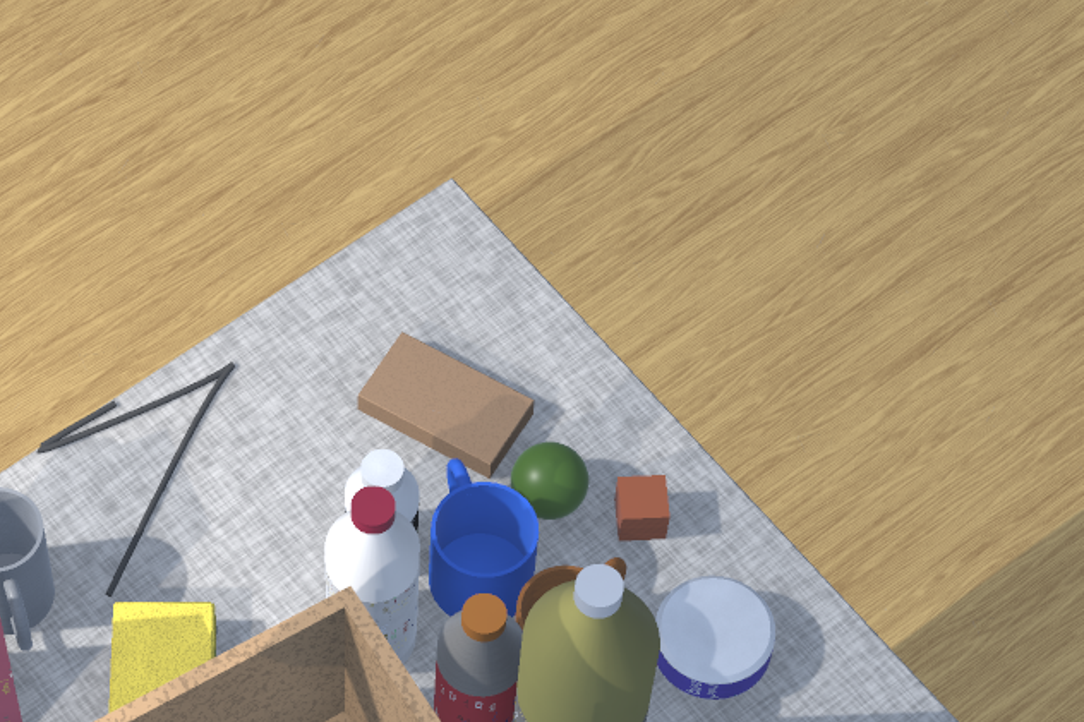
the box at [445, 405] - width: 0.07 m
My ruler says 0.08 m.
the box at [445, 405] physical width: 0.08 m
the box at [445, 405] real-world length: 0.13 m
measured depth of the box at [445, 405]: 2.9 m
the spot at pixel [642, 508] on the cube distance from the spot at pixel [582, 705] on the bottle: 0.37 m
